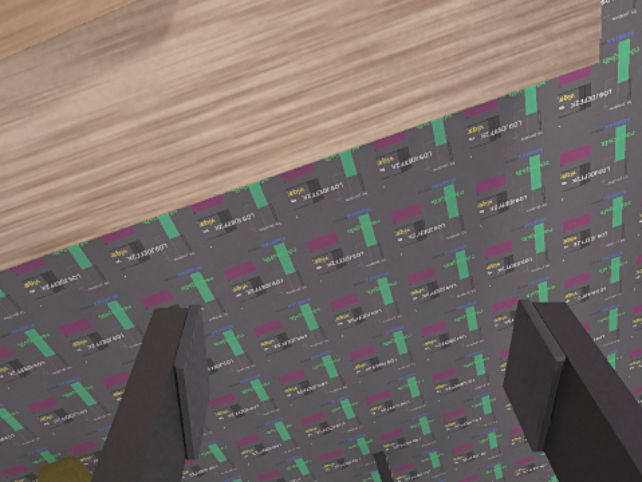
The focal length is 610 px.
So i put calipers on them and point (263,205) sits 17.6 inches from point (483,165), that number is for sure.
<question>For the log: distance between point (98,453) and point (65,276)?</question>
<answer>22.5 inches</answer>
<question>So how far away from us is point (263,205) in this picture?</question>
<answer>46.7 inches.</answer>
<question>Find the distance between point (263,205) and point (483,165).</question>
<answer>Based on your figure, 17.6 inches.</answer>
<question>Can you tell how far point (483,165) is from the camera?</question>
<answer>The camera is 48.4 inches from point (483,165).</answer>
